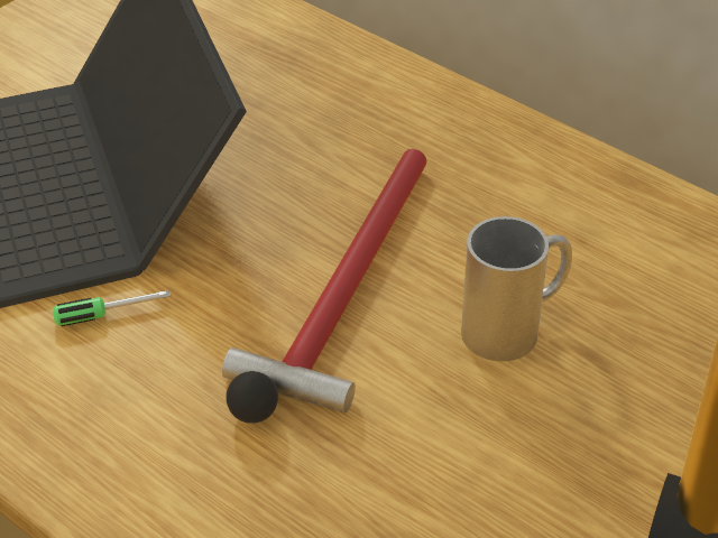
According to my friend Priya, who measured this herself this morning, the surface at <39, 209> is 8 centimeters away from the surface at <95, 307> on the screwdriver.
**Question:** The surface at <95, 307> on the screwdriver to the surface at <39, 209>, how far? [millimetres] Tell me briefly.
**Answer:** Straight line: 80 mm.

